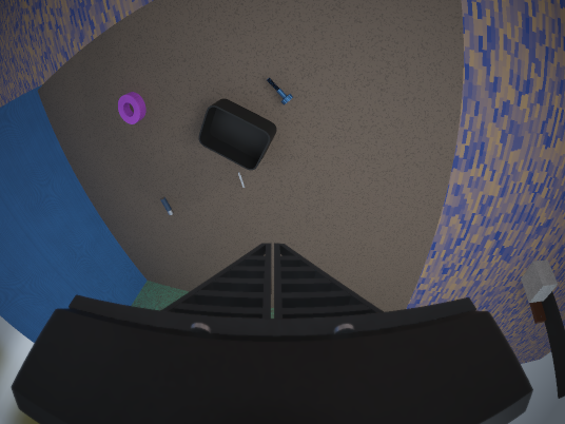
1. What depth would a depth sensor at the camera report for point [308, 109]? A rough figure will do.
0.36 metres.
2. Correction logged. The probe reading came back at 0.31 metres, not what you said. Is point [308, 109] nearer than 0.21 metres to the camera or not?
No.
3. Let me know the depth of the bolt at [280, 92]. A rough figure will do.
0.29 metres.
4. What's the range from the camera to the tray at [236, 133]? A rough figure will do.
0.36 metres.
